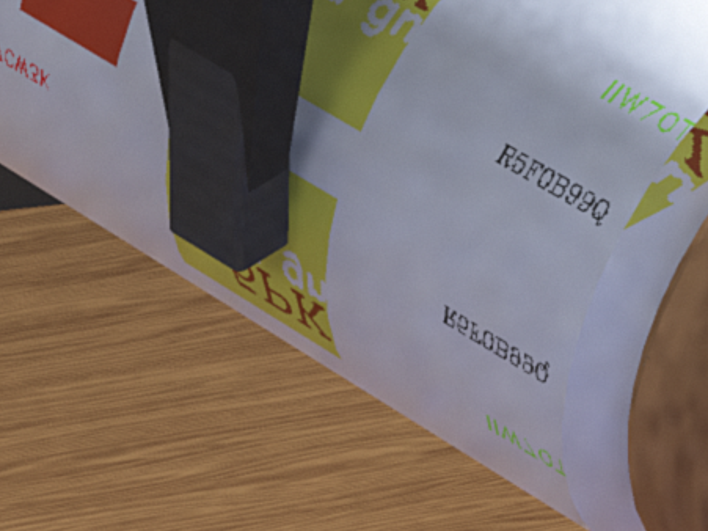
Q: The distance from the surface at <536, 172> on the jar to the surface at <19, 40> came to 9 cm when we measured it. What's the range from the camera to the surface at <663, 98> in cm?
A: 54.9 cm.
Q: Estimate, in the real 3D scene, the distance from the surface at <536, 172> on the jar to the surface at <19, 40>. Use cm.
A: 9 cm.
